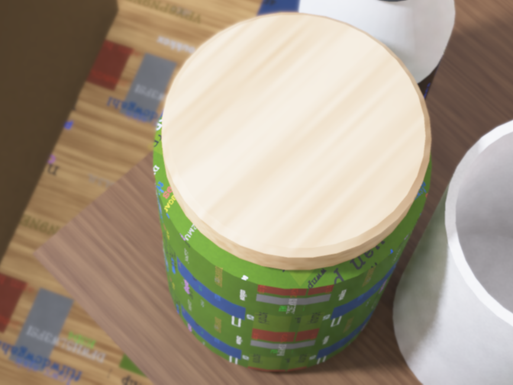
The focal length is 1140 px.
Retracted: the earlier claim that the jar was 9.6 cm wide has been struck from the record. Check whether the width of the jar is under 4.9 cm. no
